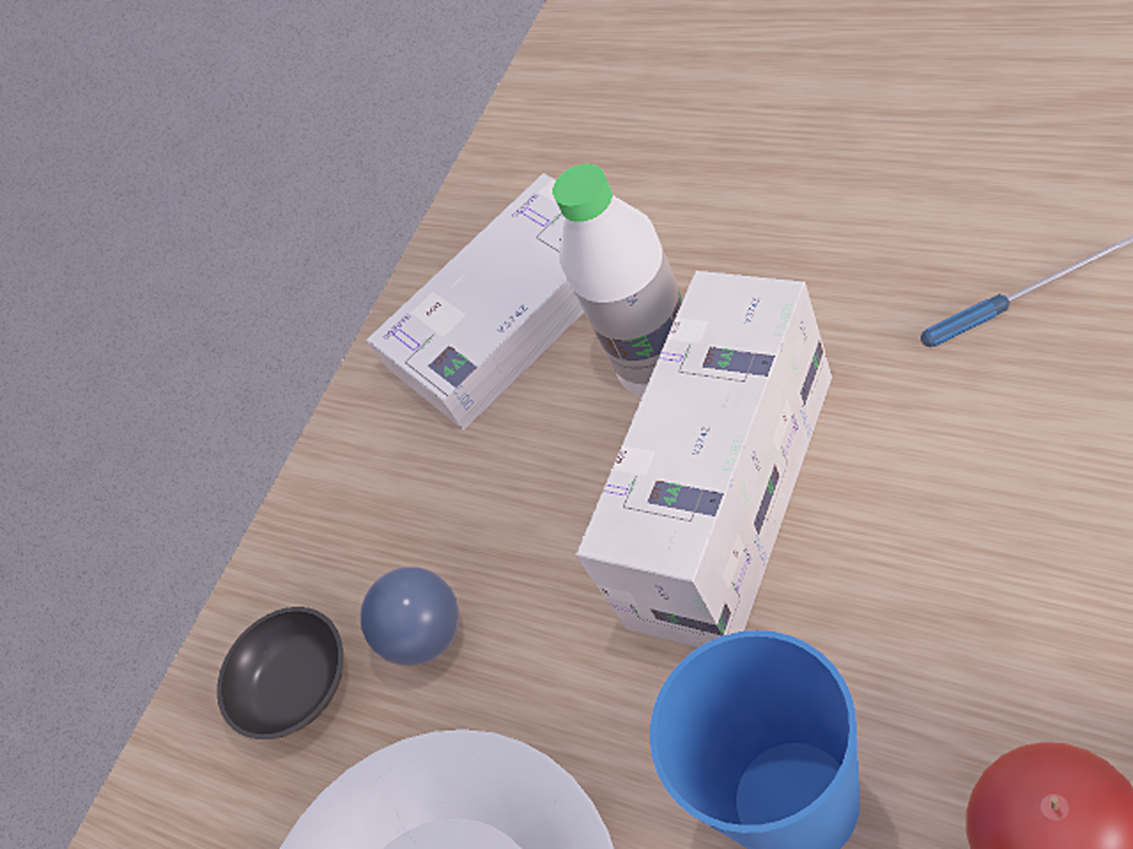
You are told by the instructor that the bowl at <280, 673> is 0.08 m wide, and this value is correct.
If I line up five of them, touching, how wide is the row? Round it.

Going by the figure you gave, it's 0.4 m.

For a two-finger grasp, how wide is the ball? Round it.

0.05 m wide.

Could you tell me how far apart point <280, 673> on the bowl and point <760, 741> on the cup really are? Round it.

It comes to 0.29 m.

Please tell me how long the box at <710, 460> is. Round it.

0.2 m.

